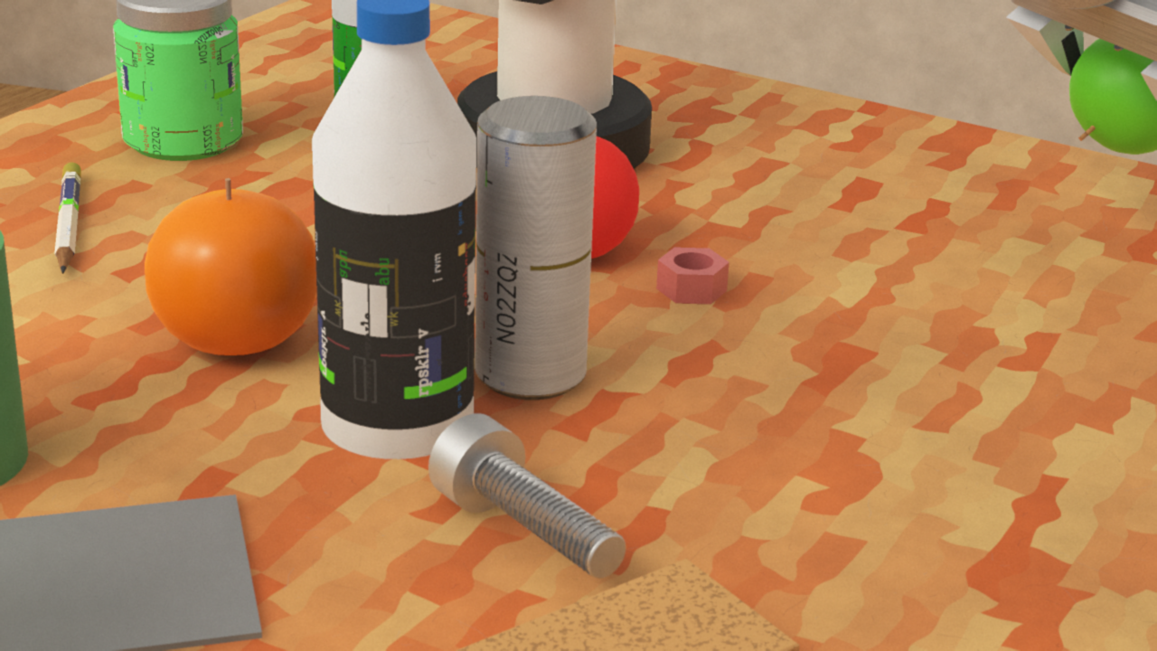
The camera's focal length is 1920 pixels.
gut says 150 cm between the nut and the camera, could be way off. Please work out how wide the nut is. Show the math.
Distance from the camera ≈ 99.2 cm
Opposite edges: (657, 274), (727, 276)
Size in the image = sqrt((727 - 657)^2 + (276 - 274)^2) = 70 px
Actual size = distance from the camera * size in the image / focal length = 99.2 * 70 / 1920 = 3.6 cm
